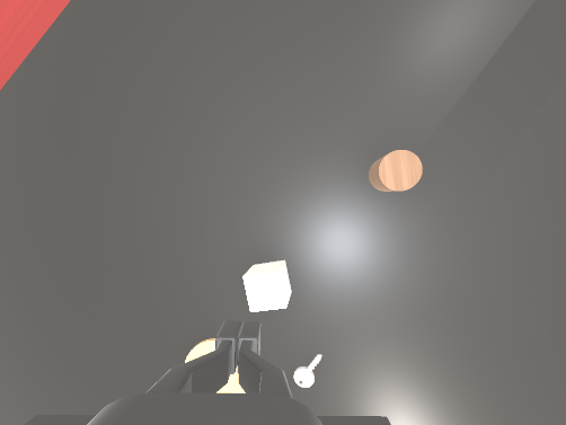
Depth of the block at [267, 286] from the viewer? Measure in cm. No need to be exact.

23 centimeters

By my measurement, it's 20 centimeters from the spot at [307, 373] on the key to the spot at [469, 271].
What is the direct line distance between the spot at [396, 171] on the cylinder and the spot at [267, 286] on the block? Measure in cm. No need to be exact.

15 centimeters

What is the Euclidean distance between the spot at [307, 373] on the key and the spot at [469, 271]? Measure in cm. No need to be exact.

20 centimeters

